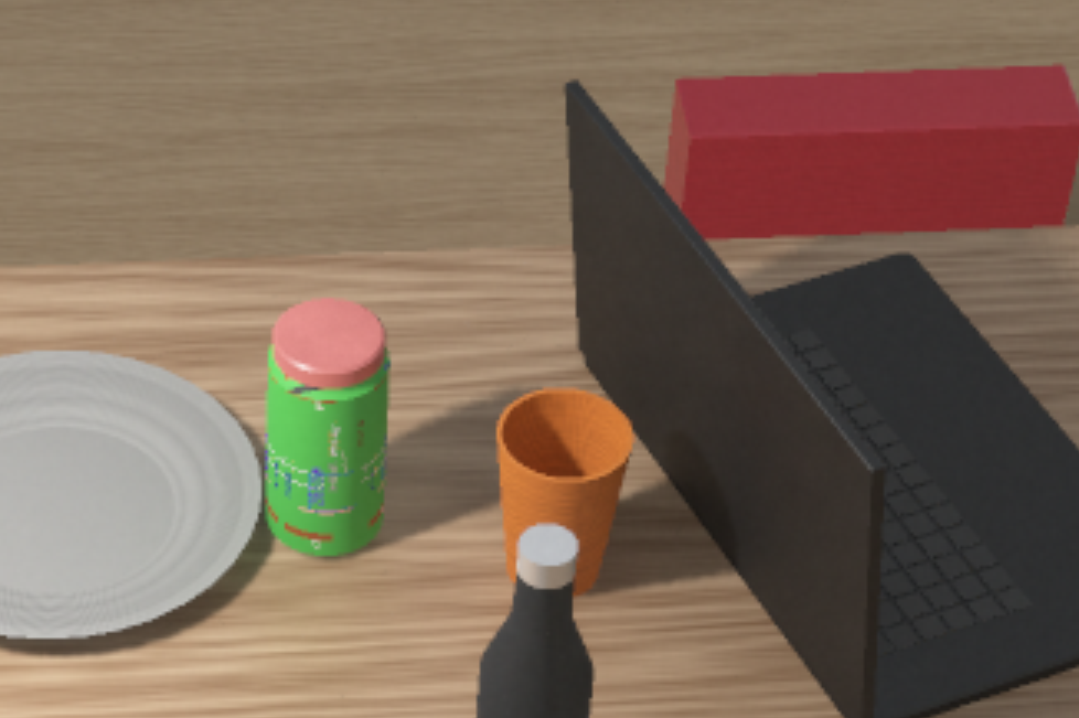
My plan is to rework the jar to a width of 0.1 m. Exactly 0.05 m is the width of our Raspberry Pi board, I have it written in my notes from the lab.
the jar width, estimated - 0.07 m.
